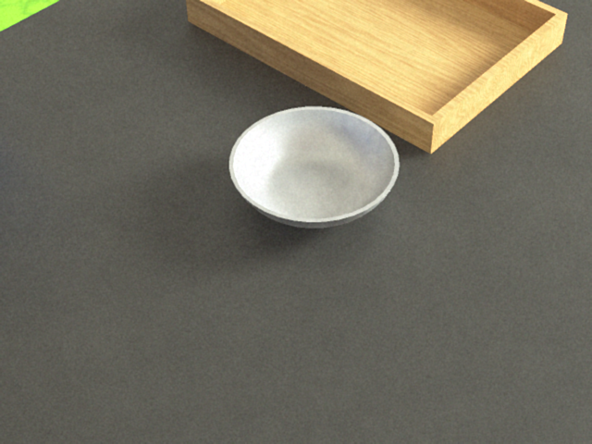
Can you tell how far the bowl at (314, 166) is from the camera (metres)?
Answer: 0.804 m
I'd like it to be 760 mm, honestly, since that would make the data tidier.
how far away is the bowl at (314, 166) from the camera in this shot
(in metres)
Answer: 0.804 m
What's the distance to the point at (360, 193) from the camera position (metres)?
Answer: 0.782 m
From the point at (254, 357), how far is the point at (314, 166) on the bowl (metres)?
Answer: 0.174 m
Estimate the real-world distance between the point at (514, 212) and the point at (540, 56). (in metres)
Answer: 0.177 m
